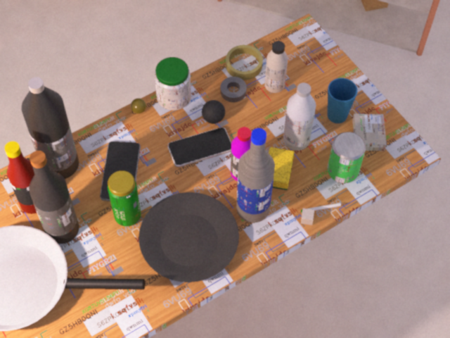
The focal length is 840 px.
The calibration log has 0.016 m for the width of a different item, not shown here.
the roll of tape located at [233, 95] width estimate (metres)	0.06
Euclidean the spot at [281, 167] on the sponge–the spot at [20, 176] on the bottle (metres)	0.58
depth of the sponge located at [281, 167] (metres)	1.92
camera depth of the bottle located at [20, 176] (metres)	1.76
